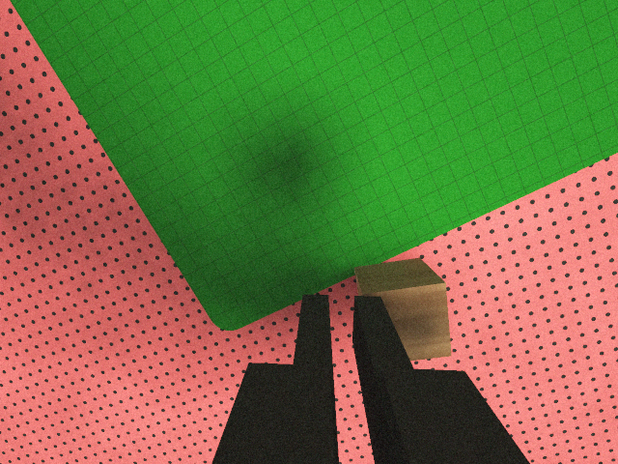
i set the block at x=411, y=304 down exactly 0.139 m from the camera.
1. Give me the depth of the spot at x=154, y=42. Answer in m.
Approx. 0.154 m
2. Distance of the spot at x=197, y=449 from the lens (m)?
Approx. 0.212 m
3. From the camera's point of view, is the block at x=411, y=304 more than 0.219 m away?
No
